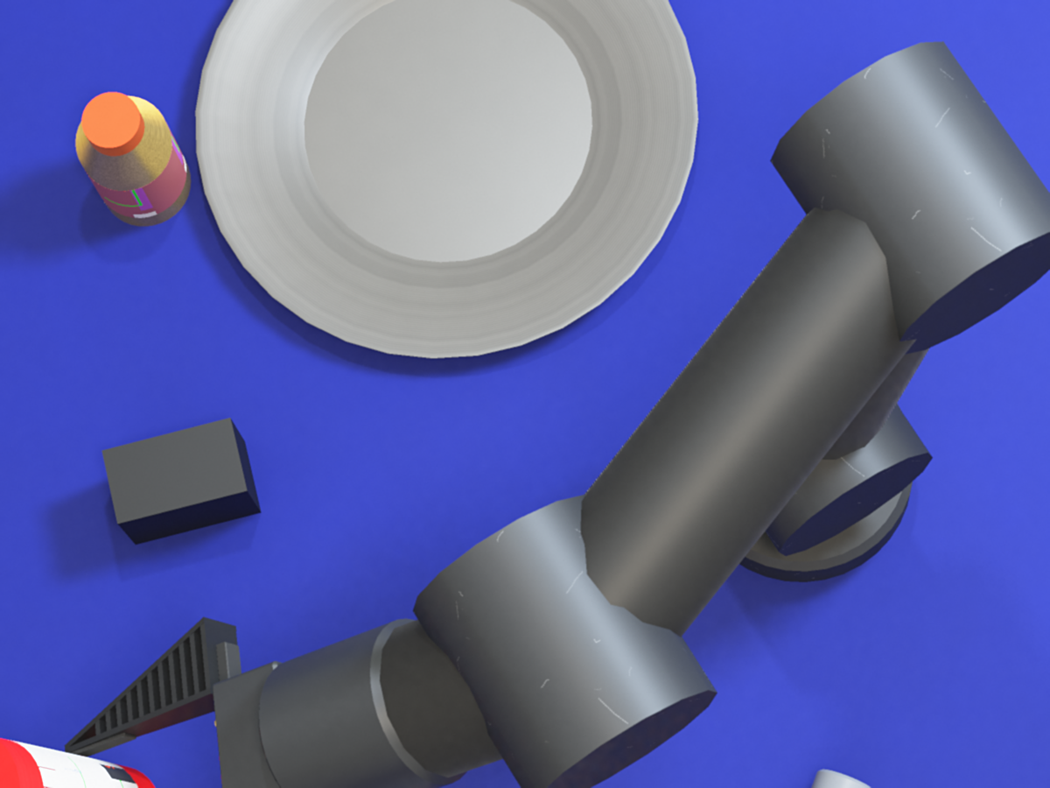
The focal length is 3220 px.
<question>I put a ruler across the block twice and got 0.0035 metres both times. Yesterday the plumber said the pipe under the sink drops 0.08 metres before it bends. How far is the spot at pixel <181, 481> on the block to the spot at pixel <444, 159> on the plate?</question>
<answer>0.23 metres</answer>
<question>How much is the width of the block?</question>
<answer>Roughly 0.07 metres. The 0.0035 metres figure must have the wrong number or unit.</answer>
